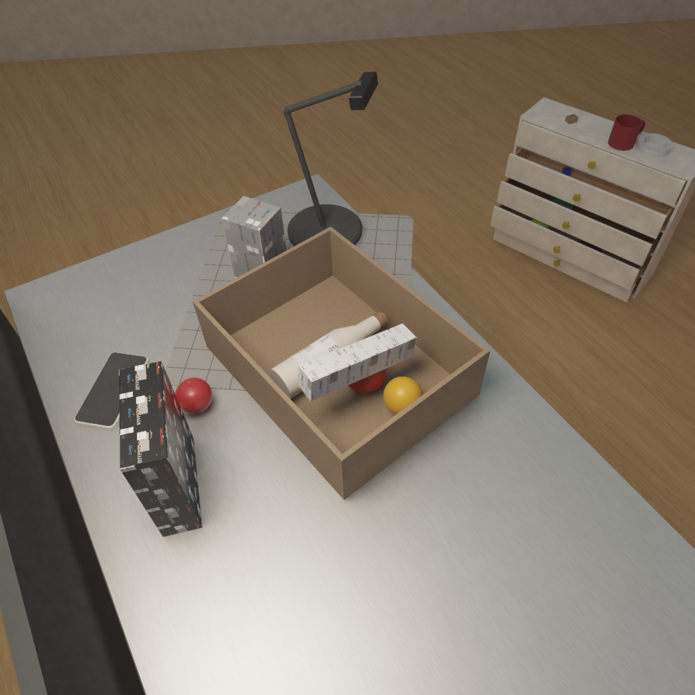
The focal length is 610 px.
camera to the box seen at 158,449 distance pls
Roughly 76.4 centimeters.

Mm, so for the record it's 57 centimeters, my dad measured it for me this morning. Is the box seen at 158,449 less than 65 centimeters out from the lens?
Yes.

